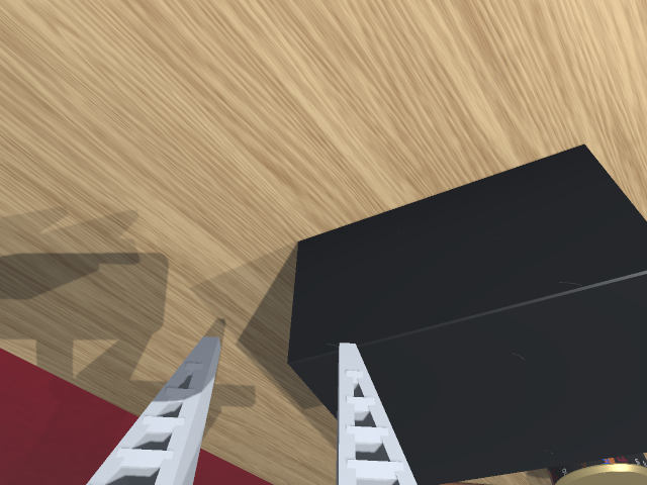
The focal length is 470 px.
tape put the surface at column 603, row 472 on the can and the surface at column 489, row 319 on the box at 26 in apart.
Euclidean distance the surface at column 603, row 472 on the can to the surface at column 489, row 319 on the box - 26 in.
